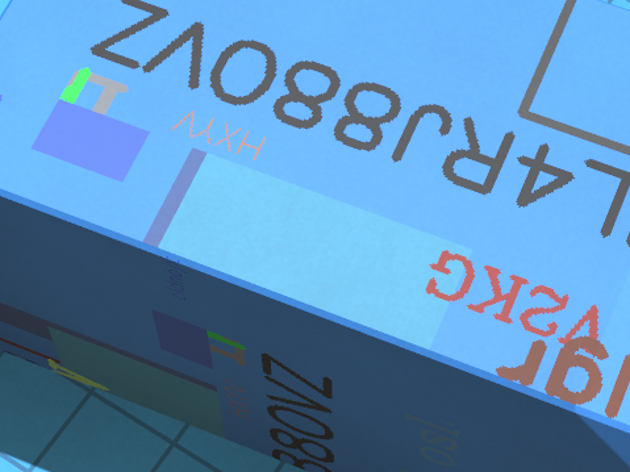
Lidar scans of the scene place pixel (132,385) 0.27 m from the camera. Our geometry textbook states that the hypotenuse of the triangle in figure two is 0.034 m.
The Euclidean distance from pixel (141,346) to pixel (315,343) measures 0.036 m.
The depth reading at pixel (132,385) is 0.27 m.
